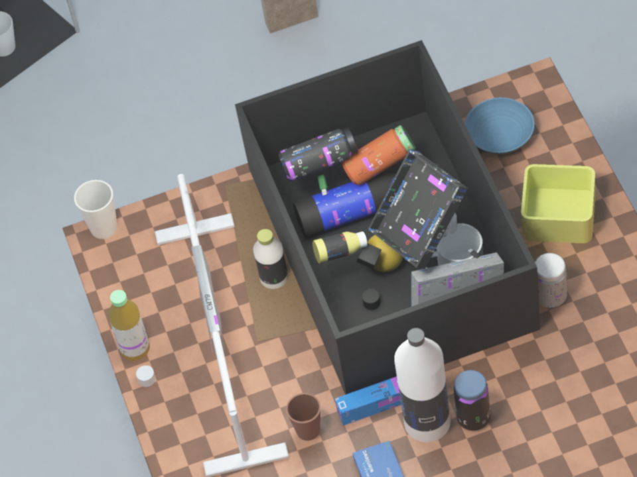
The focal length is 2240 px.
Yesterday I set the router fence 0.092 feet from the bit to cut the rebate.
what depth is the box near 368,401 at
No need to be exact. 14 feet
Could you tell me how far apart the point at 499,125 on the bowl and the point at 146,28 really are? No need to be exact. 5 feet
